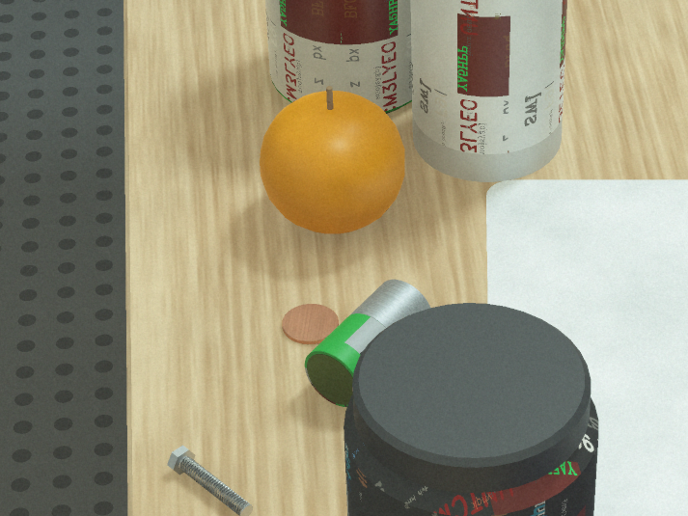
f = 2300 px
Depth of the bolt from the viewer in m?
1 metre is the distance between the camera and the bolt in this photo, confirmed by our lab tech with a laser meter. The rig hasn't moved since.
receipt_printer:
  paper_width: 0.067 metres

Using the given value, 1 metre.

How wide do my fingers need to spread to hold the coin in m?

0.026 metres wide.

